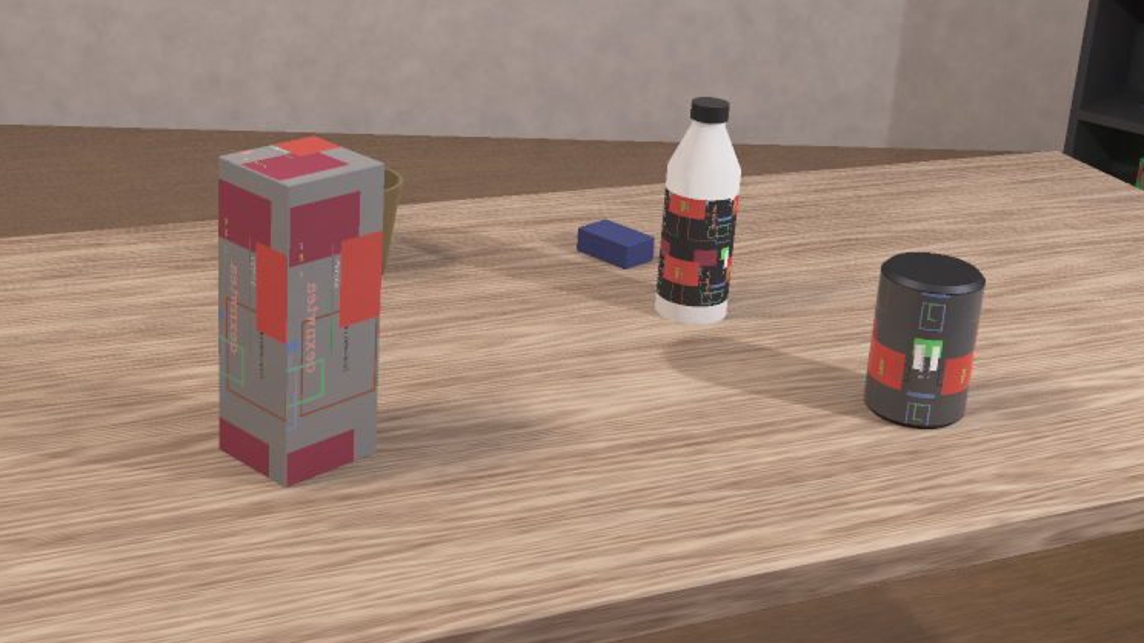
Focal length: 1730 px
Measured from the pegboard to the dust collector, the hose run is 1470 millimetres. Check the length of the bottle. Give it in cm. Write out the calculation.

Distance from the camera ≈ 135.3 cm
Endpoints: (690, 322), (710, 96)
Size in the image = √((710 - 690)² + (322 - 96)²) = 227 px
True size = distance from the camera × size in the image / focal length = 135.3 × 227 / 1730 = 17.8 cm
